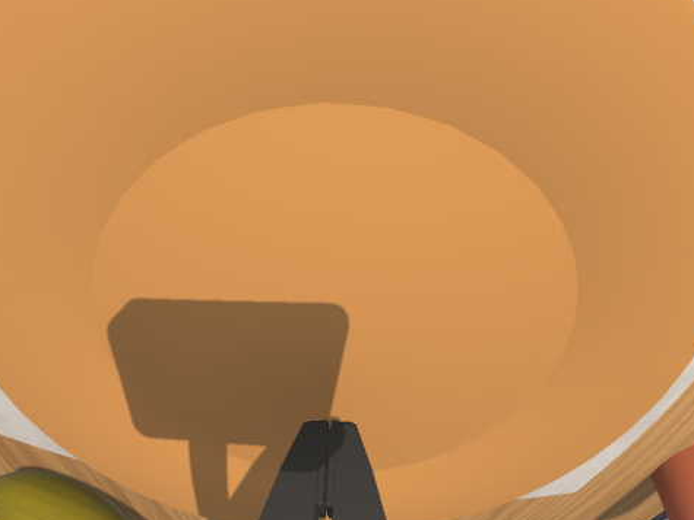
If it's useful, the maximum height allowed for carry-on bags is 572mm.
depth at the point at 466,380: 125mm
